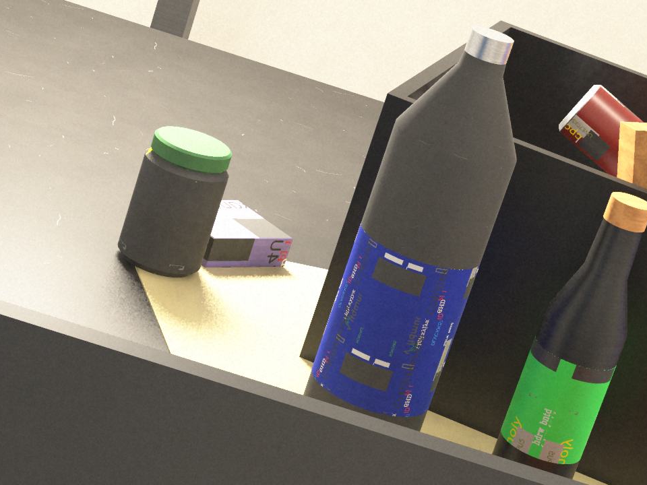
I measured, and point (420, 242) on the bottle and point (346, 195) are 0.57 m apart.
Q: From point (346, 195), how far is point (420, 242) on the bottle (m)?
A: 0.57 m
